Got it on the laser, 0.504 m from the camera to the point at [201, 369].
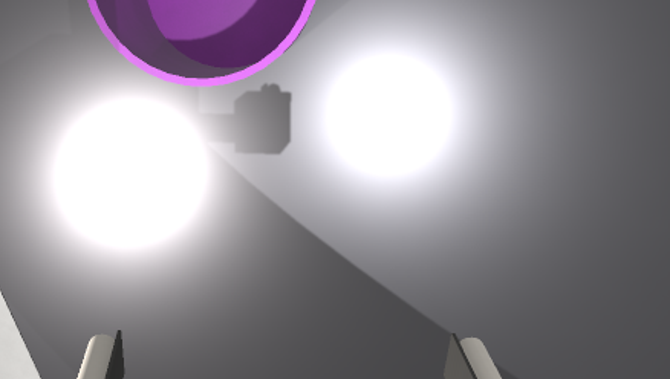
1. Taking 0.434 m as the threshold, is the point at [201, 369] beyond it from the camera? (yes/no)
yes
